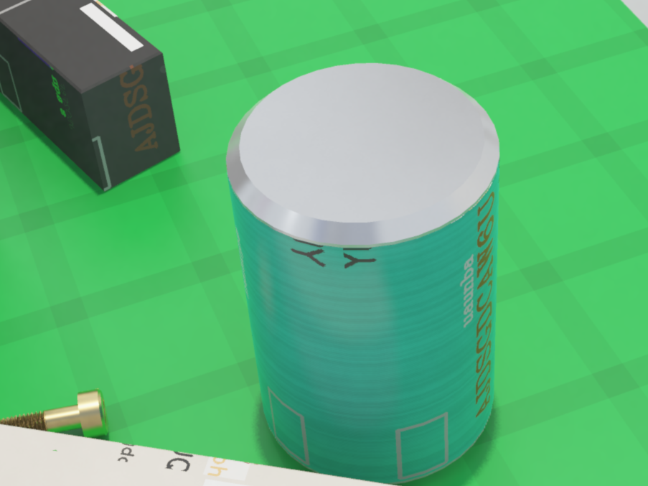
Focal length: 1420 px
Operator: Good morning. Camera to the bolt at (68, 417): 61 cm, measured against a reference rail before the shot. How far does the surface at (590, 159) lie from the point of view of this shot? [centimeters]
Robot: 72.8 cm
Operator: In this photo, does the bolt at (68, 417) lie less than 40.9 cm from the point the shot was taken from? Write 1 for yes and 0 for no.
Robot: 0
